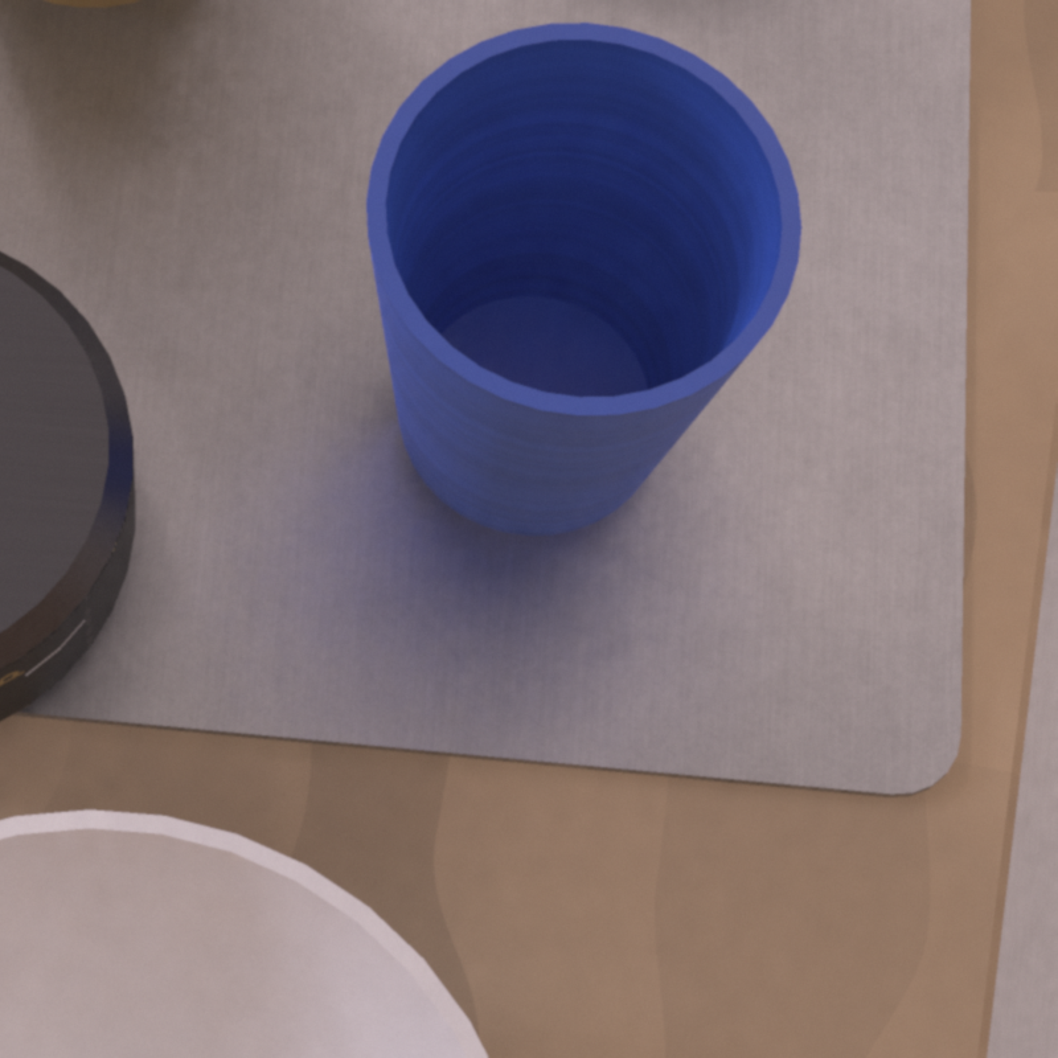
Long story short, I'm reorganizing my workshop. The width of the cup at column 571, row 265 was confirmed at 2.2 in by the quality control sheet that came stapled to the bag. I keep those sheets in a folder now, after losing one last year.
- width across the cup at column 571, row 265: 2.2 in
